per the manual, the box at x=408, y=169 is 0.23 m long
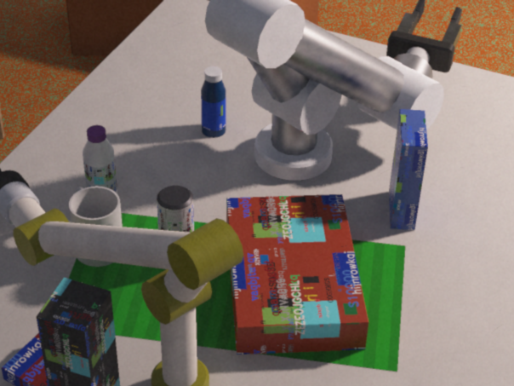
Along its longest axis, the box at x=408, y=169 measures 0.23 m.
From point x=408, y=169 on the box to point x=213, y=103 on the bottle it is 0.46 m.
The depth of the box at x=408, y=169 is 1.96 m.
